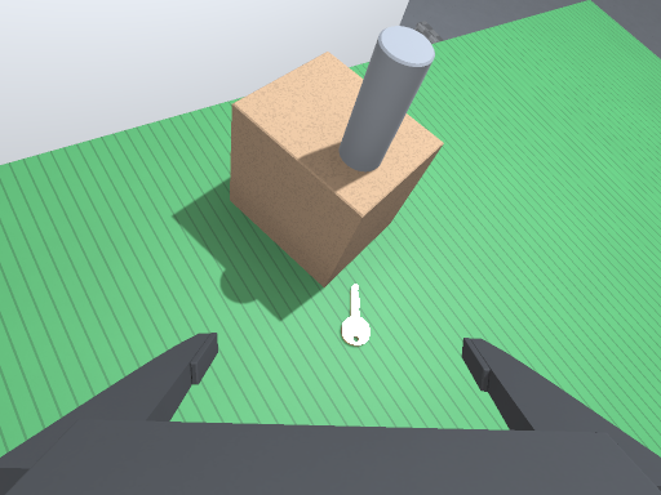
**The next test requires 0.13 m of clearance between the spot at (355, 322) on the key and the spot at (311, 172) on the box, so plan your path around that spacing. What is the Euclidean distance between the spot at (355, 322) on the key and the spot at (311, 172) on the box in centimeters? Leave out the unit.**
11

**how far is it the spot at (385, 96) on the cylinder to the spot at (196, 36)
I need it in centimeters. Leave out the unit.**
57.4

